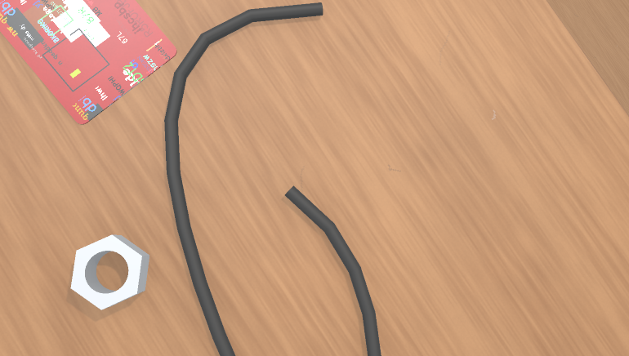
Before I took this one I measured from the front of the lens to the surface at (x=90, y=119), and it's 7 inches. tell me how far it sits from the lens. 7 inches
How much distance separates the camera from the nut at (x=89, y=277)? 6.5 inches
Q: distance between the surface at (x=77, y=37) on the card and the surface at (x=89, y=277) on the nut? 3.2 inches
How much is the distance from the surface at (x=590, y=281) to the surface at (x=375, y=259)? 3 inches
